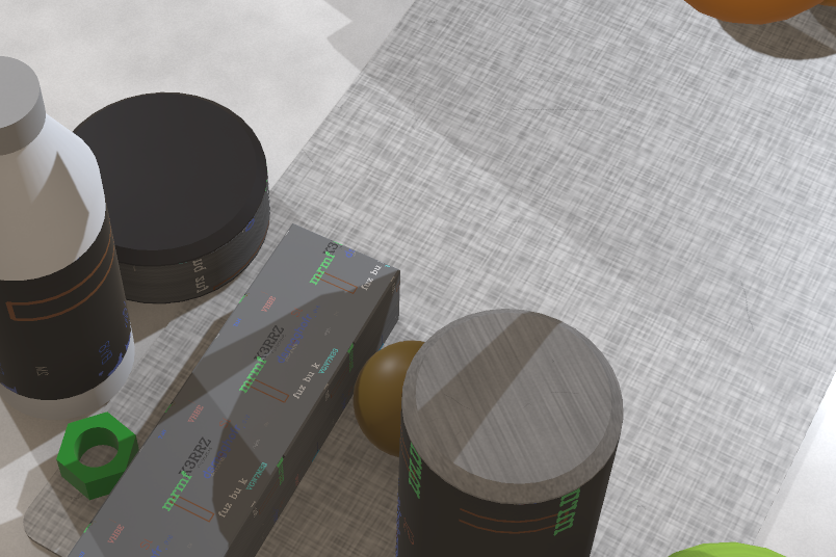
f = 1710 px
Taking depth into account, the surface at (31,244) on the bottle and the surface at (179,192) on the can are 11.5 cm apart.
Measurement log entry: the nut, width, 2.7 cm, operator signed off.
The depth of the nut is 61.9 cm.
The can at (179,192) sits 65.1 cm from the camera.
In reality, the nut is 2.7 cm wide.
